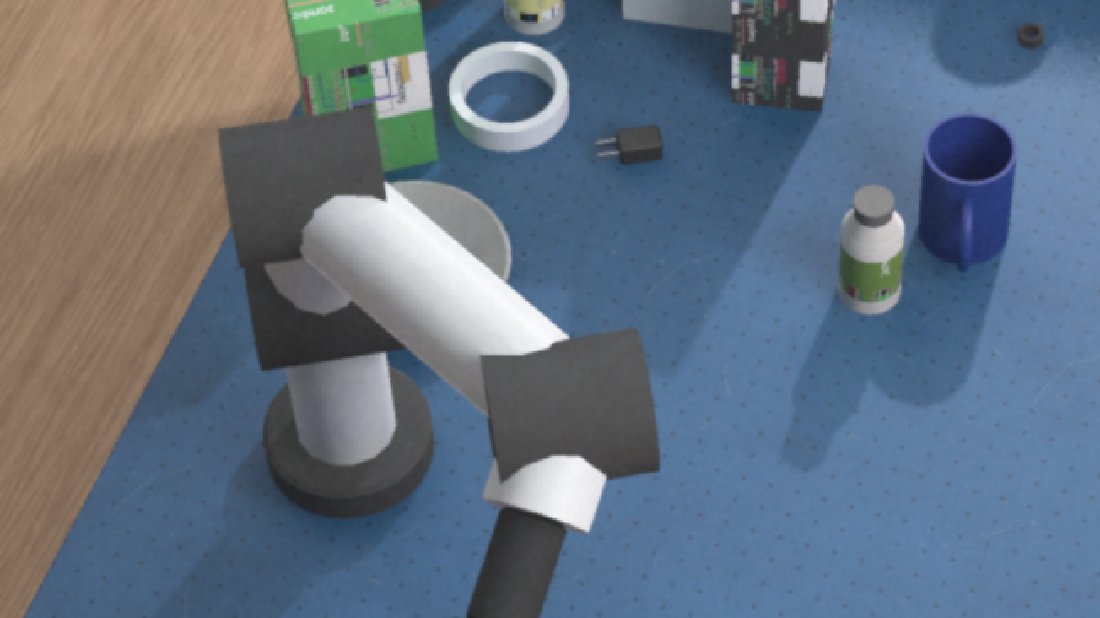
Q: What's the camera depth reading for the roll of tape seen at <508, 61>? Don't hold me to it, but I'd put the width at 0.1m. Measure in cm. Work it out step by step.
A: Actual size ≈ 9.2 cm
Edges: (451, 97), (567, 97)
Size in the image = 567 - 451 = 116 px
Focal length ≈ 3290 px
Depth = focal length × actual size / size in the image = 3290 × 9.2 / 116 = 260.9 cm
